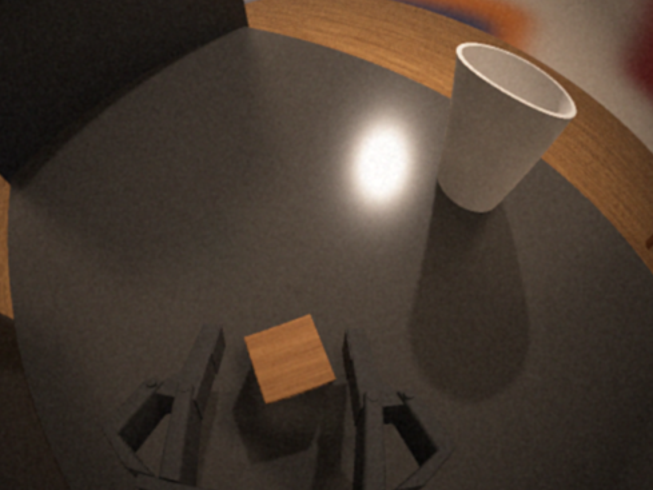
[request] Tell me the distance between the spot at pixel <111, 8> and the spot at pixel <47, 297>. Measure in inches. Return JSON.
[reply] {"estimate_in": 16.9}
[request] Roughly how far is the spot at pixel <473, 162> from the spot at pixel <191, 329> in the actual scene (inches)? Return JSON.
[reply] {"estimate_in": 8.5}
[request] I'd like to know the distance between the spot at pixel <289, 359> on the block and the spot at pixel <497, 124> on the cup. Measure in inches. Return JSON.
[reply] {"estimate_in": 6.7}
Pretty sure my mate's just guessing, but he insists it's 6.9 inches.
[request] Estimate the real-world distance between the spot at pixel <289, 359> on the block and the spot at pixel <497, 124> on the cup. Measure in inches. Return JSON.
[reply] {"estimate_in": 6.7}
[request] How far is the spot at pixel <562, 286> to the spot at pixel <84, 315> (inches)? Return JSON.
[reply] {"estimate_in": 15.2}
